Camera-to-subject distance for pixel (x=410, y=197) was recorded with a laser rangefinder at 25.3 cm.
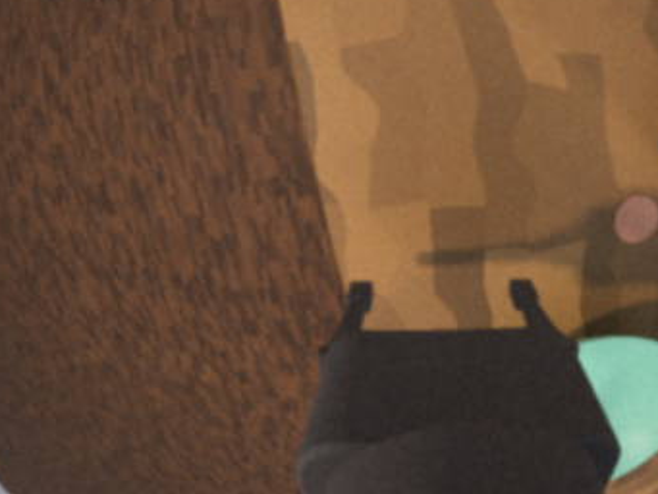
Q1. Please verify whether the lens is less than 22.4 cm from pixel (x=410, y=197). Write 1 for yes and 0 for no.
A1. 0

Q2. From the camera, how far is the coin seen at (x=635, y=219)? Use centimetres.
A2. ~22 cm

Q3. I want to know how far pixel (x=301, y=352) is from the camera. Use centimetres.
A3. ~142.1 cm

